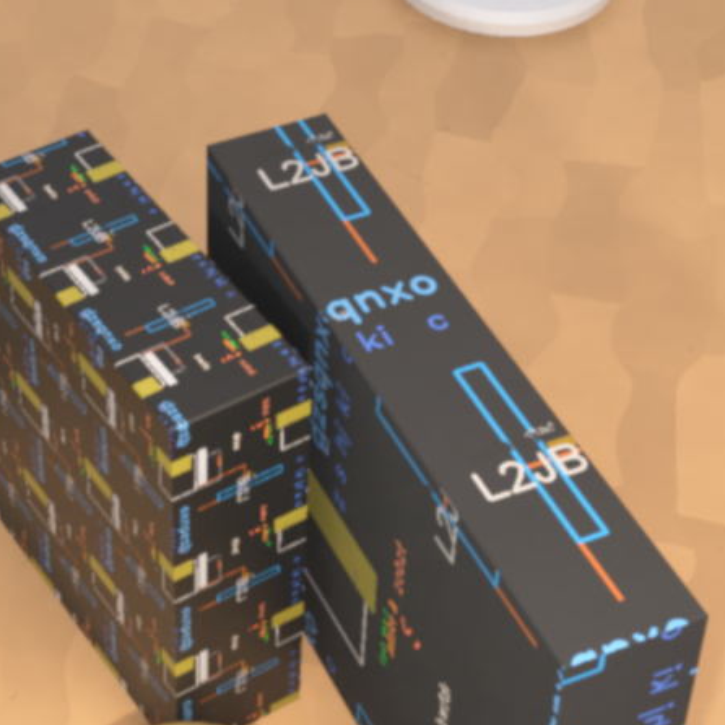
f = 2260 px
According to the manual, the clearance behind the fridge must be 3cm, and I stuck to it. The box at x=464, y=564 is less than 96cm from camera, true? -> Yes.
